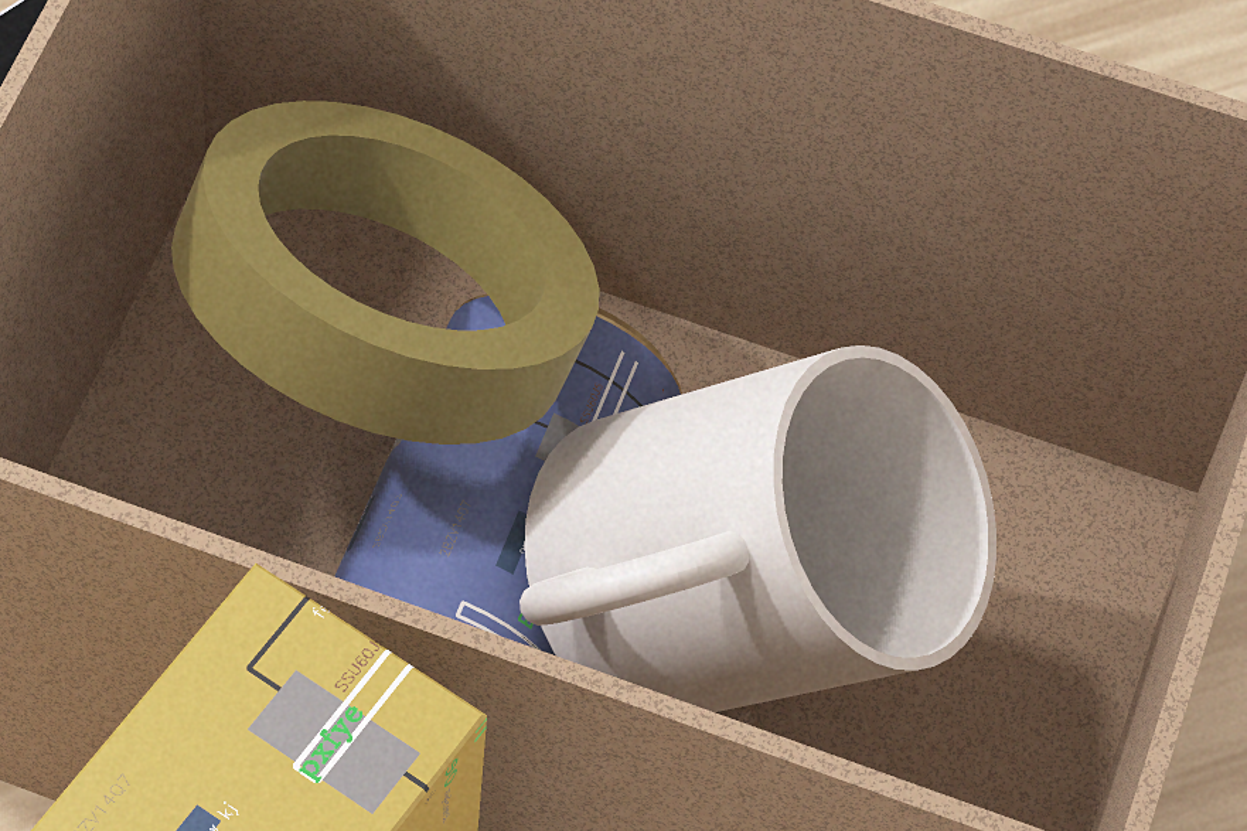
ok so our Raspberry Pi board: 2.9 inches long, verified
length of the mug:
4.5 inches
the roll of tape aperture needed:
4 inches
